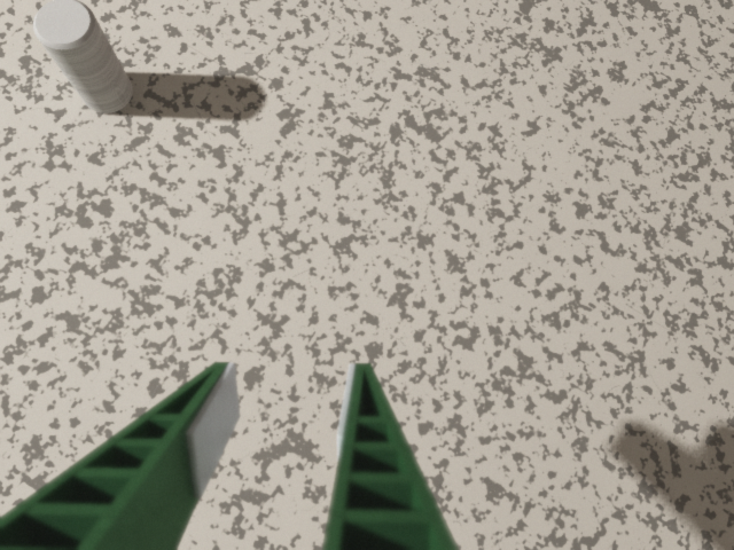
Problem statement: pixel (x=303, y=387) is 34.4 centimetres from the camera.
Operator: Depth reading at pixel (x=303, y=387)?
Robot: Depth: 34.4 centimetres.
